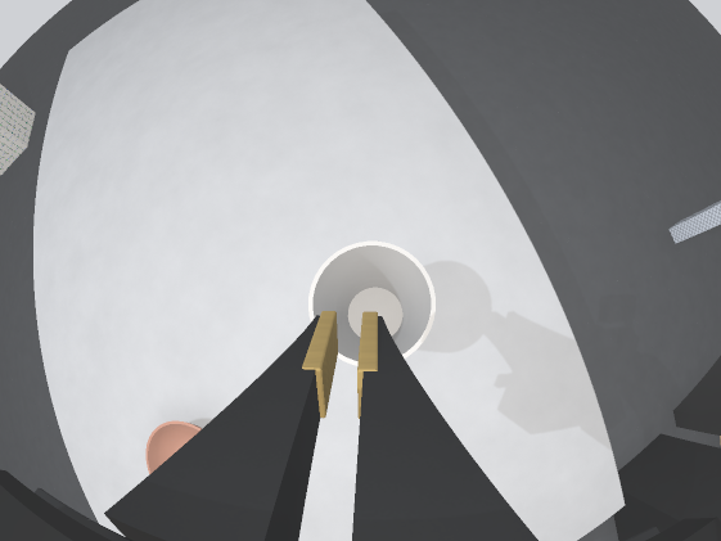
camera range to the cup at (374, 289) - 30.8 centimetres
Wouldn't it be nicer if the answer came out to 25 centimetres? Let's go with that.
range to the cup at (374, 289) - 30.8 centimetres
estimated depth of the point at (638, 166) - 95.4 centimetres
